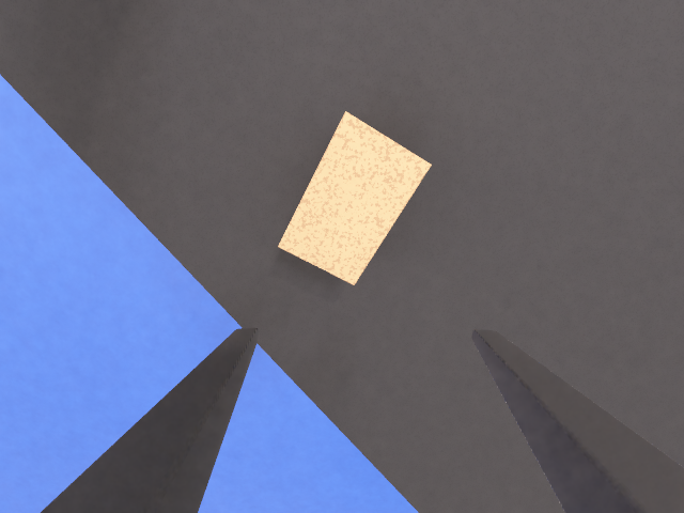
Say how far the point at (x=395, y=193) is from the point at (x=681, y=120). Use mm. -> 252mm
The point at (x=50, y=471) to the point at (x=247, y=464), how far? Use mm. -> 1071mm
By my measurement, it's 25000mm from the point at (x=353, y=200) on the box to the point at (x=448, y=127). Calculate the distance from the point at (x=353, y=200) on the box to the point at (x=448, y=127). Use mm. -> It looks closer to 111mm, so I'd double-check that 25000mm.
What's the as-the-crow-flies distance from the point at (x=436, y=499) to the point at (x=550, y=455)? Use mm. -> 475mm
